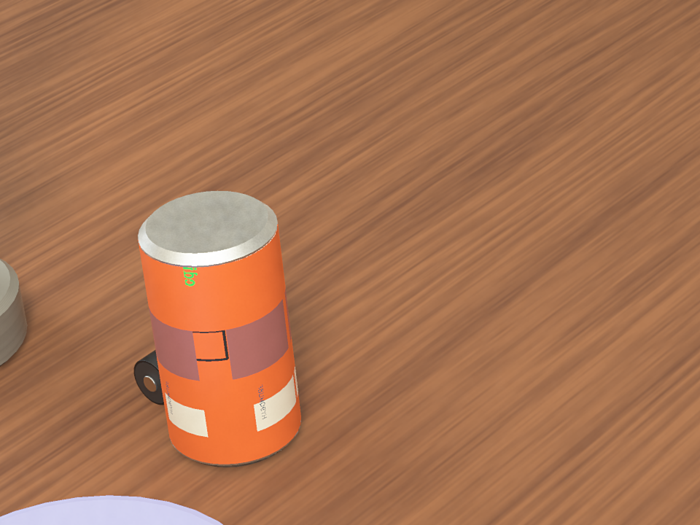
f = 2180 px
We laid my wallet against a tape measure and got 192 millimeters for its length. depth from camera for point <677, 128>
1316 millimeters
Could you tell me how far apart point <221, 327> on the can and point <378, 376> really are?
130 millimeters
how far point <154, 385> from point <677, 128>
392 millimeters
